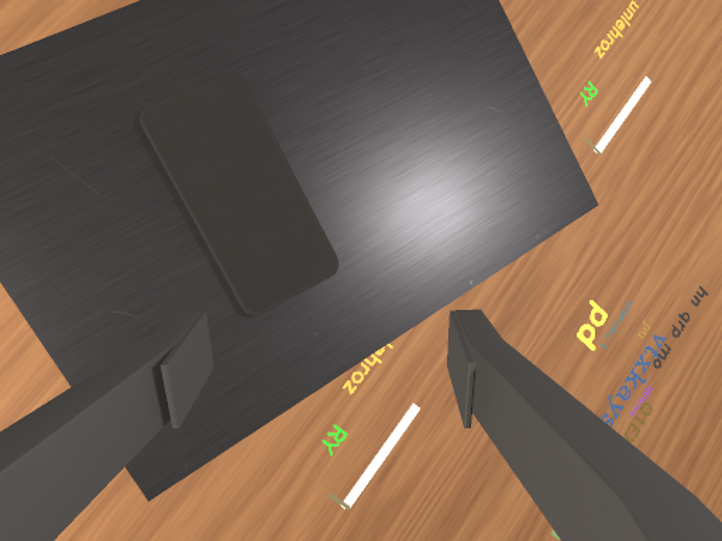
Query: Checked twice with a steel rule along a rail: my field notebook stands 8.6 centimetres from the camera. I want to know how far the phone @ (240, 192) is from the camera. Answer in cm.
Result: 30 centimetres.
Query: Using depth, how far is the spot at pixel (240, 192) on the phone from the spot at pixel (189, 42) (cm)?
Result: 10.1 centimetres.
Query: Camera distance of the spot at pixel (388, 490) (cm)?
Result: 33.2 centimetres.
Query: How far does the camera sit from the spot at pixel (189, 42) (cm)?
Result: 30.1 centimetres.
